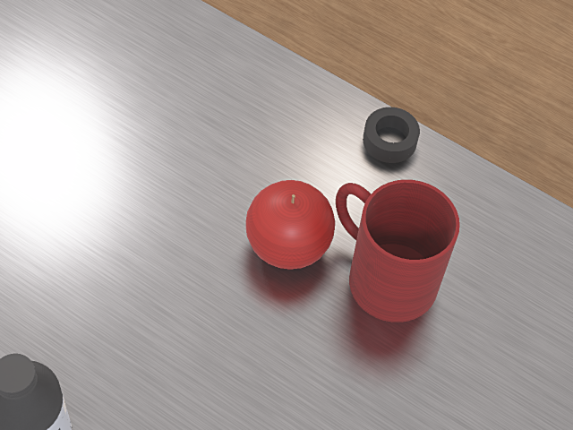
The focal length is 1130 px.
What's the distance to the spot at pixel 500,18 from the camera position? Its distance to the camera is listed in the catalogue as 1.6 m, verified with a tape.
1.6 m.
